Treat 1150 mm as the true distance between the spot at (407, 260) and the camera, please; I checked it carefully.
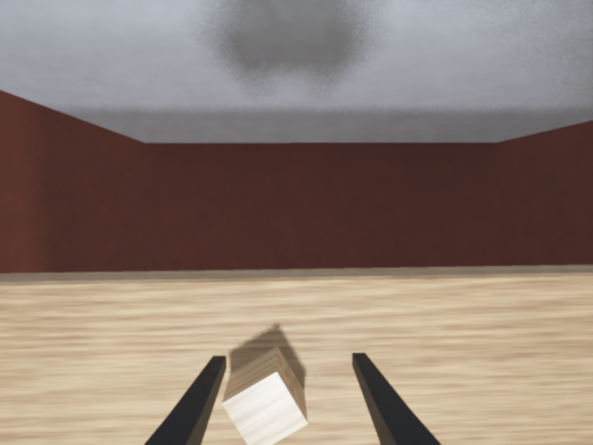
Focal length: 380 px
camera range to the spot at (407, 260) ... 1150 mm
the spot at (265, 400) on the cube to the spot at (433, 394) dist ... 118 mm
